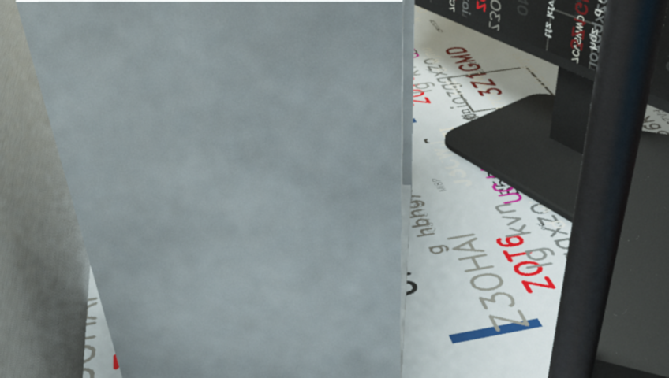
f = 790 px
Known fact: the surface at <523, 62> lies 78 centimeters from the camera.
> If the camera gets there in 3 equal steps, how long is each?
26 centimeters
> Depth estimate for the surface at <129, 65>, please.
31.5 centimeters
